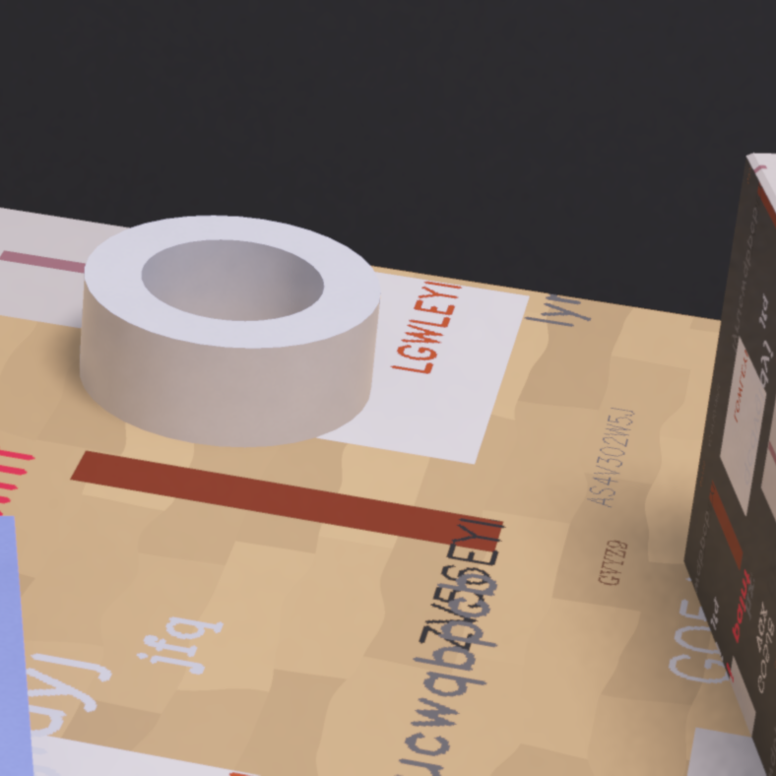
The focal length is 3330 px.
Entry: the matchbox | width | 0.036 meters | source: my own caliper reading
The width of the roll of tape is 0.051 meters.
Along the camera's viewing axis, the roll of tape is 0.558 meters out.
